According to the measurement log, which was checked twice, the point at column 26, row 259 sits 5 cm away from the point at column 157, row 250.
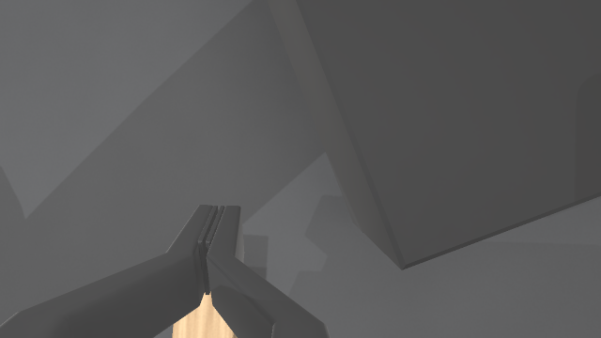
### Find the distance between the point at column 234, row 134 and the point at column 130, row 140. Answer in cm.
Around 4 cm.

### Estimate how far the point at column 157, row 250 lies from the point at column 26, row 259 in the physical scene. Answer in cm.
5 cm.

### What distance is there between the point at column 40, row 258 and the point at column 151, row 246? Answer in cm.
Around 4.3 cm.

